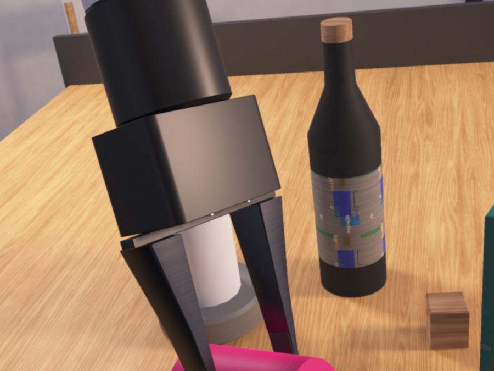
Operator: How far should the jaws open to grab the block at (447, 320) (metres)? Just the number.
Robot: 0.04
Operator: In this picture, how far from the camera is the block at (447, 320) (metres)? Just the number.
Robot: 0.7
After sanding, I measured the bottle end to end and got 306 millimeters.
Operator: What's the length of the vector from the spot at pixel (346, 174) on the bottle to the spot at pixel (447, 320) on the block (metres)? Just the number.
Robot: 0.175
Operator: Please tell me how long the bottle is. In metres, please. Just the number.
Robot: 0.306
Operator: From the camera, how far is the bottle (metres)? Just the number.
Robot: 0.74
